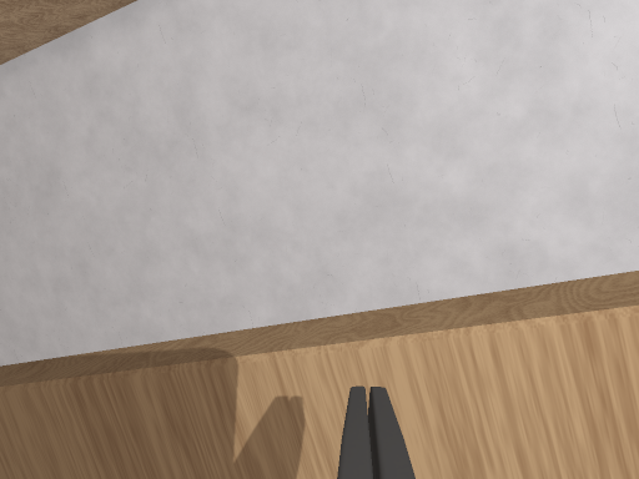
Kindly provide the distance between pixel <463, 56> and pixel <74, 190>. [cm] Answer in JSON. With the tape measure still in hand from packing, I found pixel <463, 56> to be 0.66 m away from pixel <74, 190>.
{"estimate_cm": 66}
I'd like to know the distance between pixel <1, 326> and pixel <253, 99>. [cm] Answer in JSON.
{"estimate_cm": 71.3}
